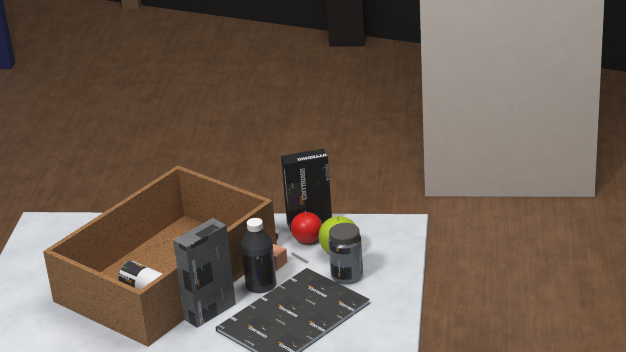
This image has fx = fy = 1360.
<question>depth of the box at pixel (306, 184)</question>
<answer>About 2.78 m.</answer>
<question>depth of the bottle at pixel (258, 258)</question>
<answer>About 2.6 m from the camera.</answer>
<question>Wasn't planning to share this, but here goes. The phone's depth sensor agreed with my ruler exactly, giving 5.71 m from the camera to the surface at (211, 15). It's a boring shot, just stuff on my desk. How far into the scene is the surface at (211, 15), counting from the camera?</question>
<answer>5.71 m, going by the figure you gave.</answer>
